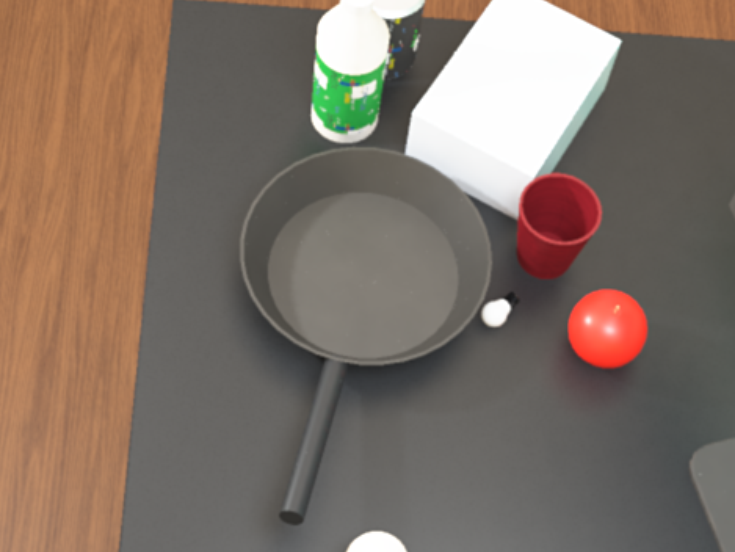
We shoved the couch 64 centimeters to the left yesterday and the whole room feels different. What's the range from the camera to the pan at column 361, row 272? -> The range from the camera to the pan at column 361, row 272 is 152 centimeters.
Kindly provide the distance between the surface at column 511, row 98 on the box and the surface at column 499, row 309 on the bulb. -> The straight-line distance between the surface at column 511, row 98 on the box and the surface at column 499, row 309 on the bulb is 22 centimeters.
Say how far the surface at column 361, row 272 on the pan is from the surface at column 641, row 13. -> The 3D distance between the surface at column 361, row 272 on the pan and the surface at column 641, row 13 comes to 131 centimeters.
